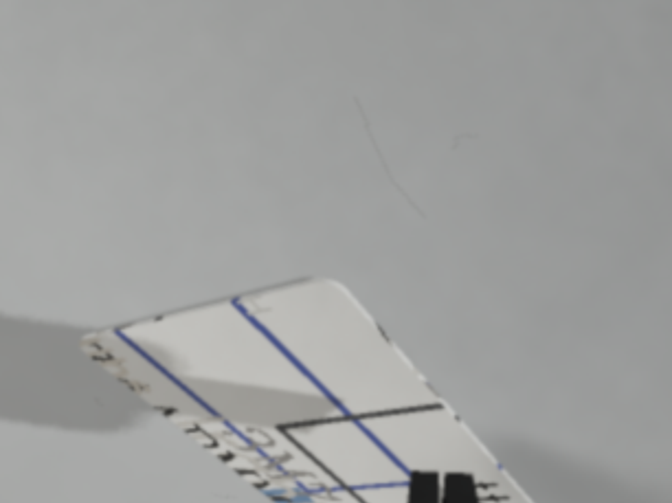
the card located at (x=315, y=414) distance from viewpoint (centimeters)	13.4
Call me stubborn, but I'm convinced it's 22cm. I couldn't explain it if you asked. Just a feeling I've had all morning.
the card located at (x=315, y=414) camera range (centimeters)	13.4
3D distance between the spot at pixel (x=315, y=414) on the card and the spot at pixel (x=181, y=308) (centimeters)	3.1
